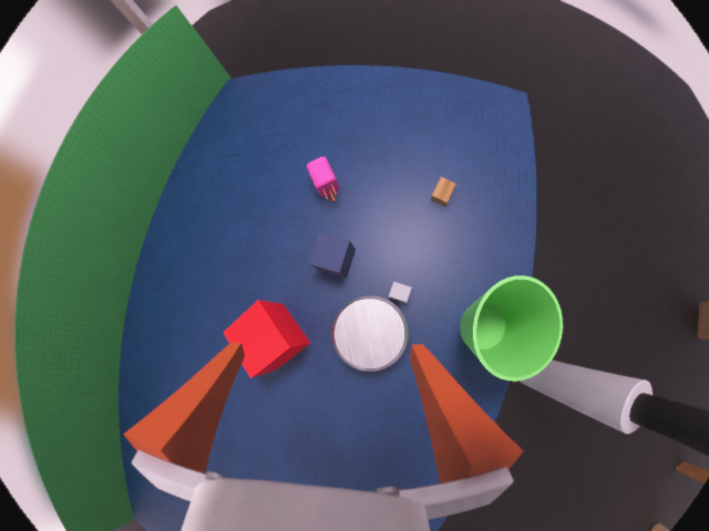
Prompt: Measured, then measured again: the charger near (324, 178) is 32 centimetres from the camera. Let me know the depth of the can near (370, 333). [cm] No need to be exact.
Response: Seen from the camera, the can near (370, 333) lies at a depth of 27 centimetres.

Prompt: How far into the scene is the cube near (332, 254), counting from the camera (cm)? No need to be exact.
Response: The cube near (332, 254) sits 29 centimetres from the camera.

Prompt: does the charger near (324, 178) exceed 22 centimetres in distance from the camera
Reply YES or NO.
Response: YES.

